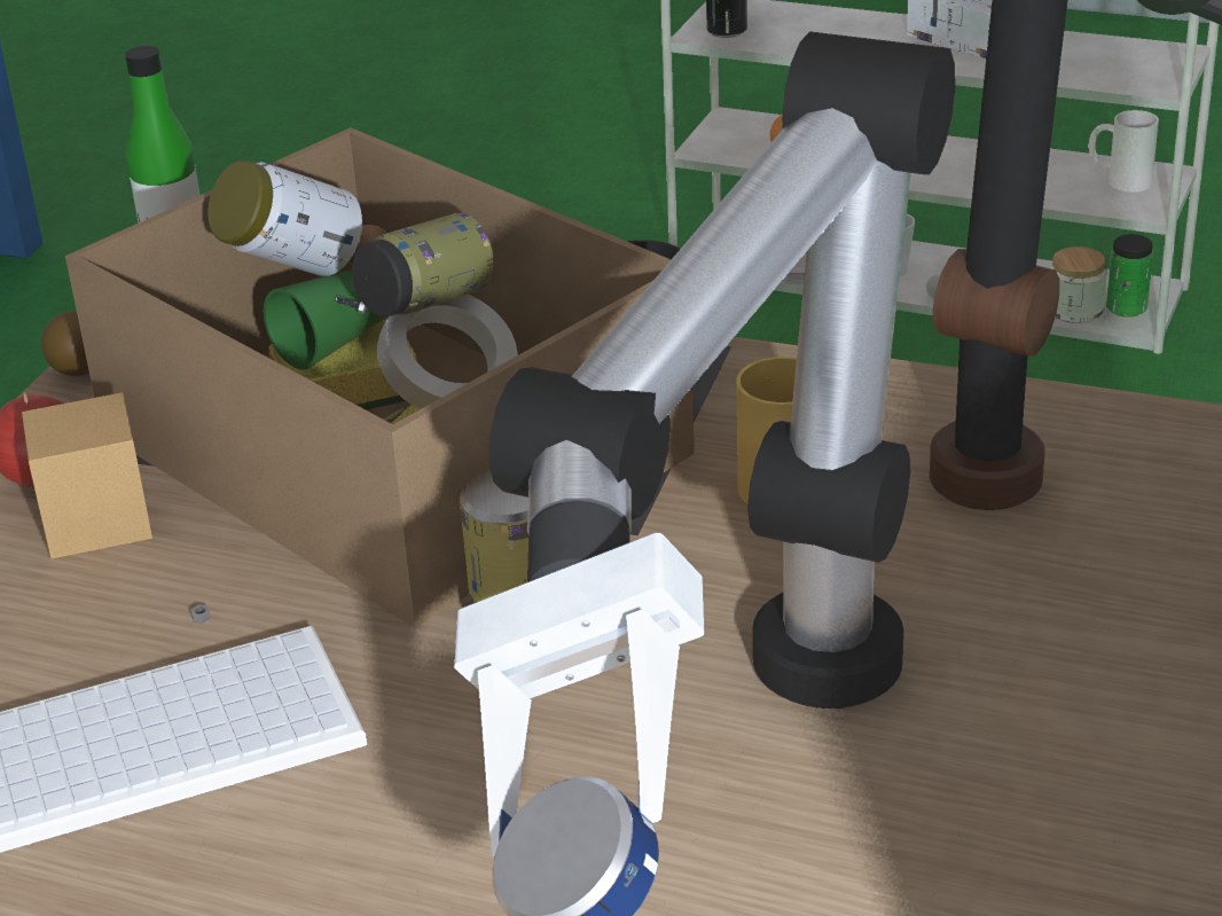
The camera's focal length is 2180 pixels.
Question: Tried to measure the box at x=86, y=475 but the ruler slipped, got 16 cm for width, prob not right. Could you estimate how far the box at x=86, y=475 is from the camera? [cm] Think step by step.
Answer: Real size: about 7.8 cm
Edges: (34, 485), (137, 465)
Size in pixels = sqrt((137 - 34)^2 + (485 - 465)^2) = 105 px
Distance from the camera = focal length * real size / size in pixels = 2180 * 7.8 / 105 = 161.9 cm
